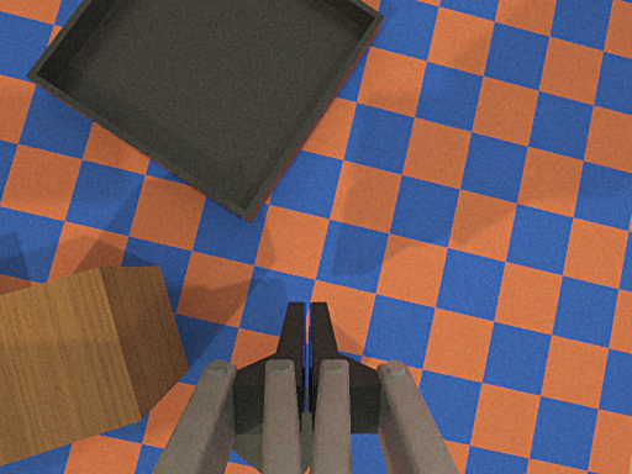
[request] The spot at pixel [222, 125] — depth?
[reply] 0.169 m.
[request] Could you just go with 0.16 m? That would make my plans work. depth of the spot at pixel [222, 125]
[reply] 0.169 m.
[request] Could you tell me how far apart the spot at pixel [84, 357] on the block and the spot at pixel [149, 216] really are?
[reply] 0.07 m.
